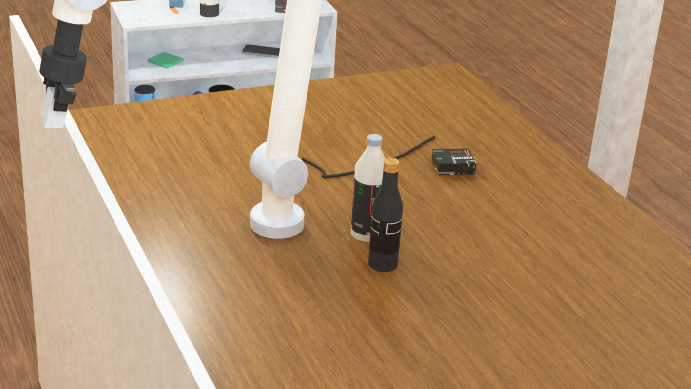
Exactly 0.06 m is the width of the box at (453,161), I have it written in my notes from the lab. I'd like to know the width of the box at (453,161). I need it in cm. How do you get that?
Actual size = 6.0 cm, as given
No estimate is needed, so the answer is 6.0 cm.
